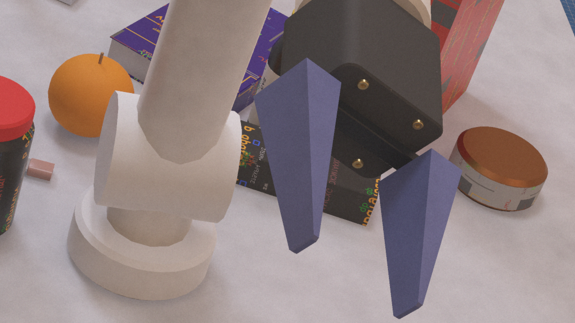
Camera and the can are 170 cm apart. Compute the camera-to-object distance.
170 cm
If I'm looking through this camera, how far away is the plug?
150.5 cm
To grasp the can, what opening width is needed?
11.4 cm
